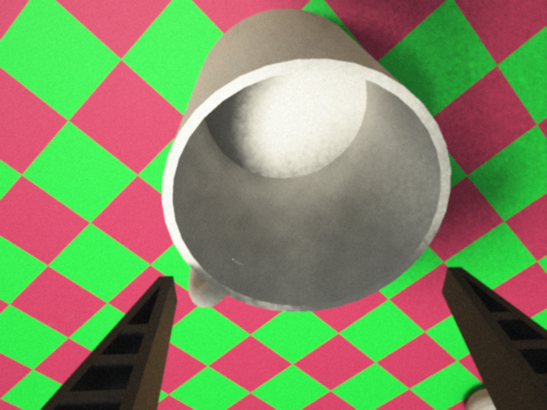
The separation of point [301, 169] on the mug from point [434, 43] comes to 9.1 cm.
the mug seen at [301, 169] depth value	24.5 cm
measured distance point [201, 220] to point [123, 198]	10.4 cm
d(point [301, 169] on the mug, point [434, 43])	9.1 cm
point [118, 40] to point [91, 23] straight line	1.4 cm
